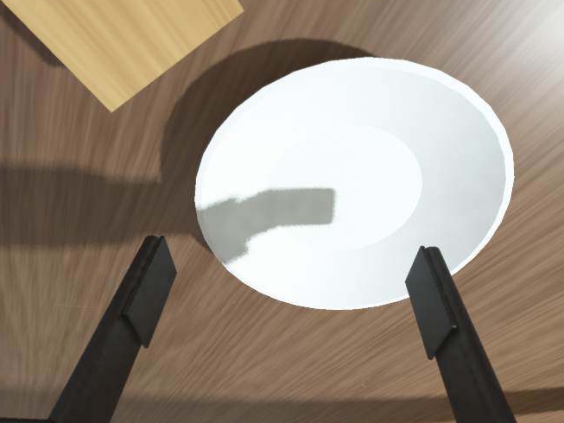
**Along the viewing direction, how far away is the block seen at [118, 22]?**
8 cm

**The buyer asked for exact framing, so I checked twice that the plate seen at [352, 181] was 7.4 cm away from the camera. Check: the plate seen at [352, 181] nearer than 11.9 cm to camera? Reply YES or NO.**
YES

